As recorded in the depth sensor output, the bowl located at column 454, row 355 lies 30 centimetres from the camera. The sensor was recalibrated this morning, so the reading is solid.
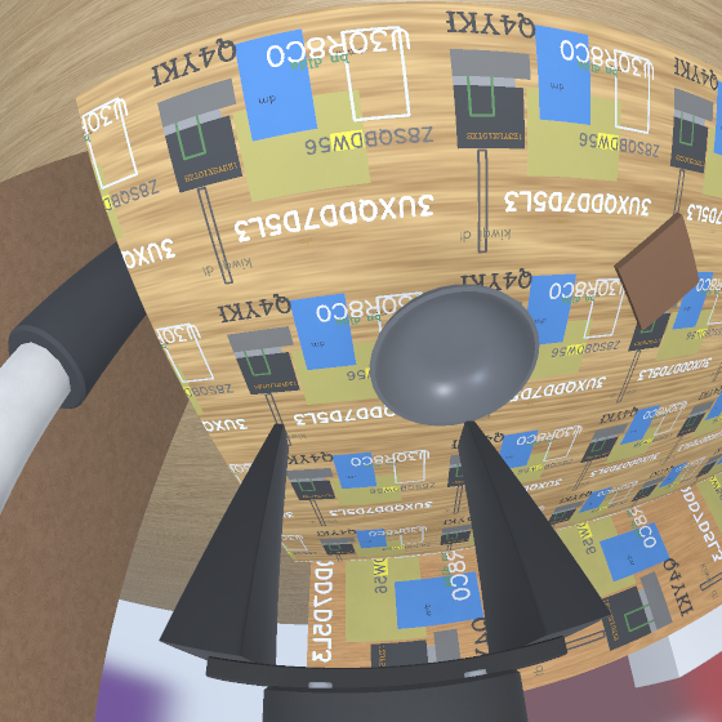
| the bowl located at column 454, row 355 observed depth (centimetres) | 30 |
